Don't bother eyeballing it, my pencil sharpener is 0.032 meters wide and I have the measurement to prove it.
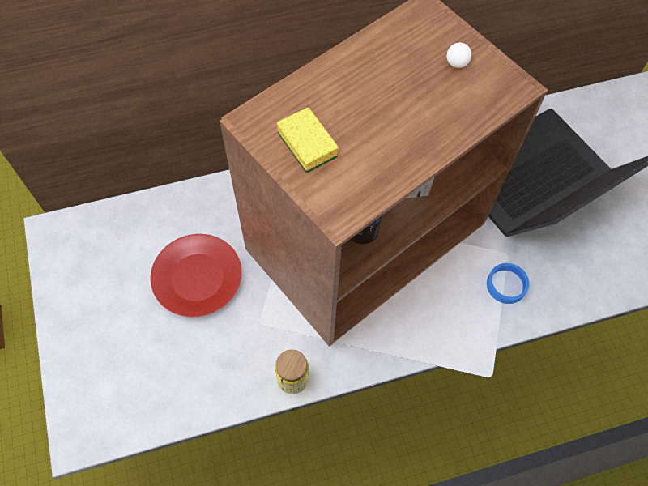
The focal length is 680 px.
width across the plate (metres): 0.204
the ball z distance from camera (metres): 1.184
